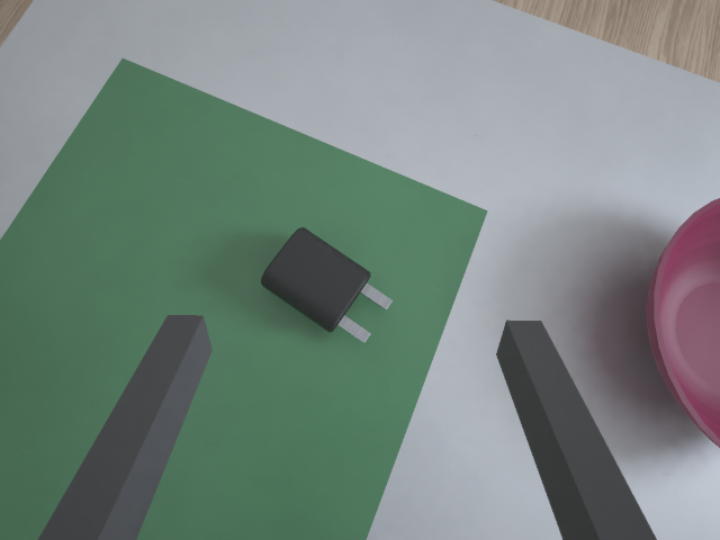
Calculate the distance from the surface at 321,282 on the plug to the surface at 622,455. Somewhere around 7.7 inches.
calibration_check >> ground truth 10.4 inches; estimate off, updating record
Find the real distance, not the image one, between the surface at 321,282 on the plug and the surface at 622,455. It's 10.4 inches.
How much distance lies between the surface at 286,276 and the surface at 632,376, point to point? It comes to 11.2 inches.
